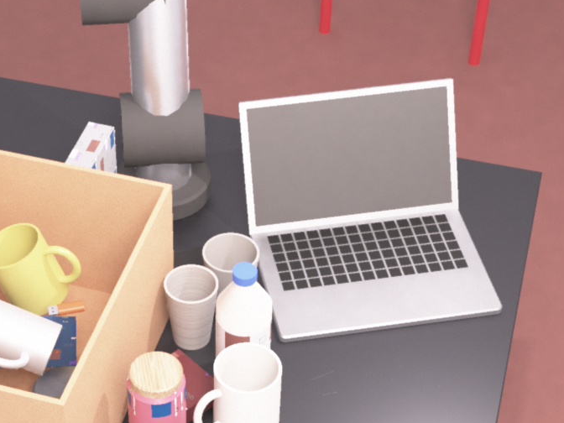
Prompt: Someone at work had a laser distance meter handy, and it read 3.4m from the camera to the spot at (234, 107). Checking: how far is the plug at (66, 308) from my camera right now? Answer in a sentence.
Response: The plug at (66, 308) sits 1.78m from the camera.

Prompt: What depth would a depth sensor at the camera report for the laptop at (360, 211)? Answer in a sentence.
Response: In camera coordinates, the laptop at (360, 211) has a depth of 2.09m.

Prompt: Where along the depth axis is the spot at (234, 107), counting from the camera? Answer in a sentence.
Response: Relative to the camera, the spot at (234, 107) sits at a depth of 3.4m.

